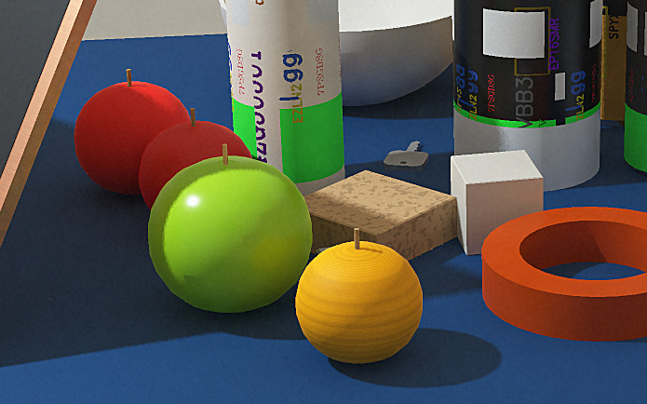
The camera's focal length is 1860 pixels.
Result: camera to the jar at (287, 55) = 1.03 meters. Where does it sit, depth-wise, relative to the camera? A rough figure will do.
1.03 meters
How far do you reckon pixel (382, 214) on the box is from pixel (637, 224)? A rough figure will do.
approximately 0.14 meters
